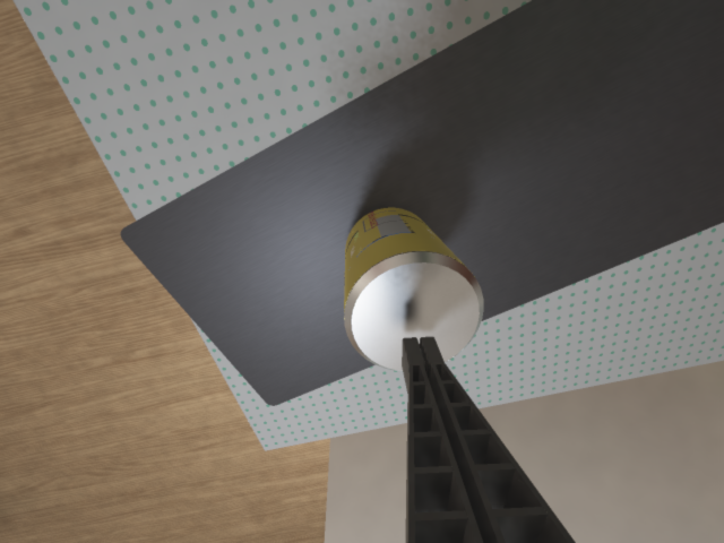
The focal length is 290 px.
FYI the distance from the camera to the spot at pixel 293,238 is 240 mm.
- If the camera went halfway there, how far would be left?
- 120 mm
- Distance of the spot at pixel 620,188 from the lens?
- 236 mm
